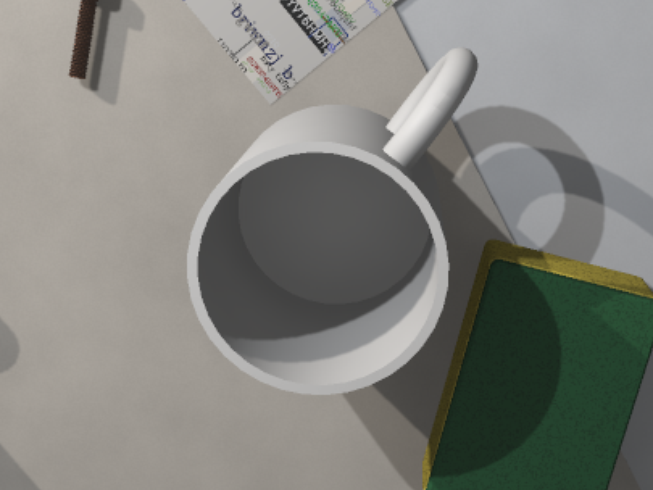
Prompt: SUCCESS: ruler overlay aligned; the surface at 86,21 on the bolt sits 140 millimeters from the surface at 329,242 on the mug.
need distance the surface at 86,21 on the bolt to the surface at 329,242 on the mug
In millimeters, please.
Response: 140 millimeters.

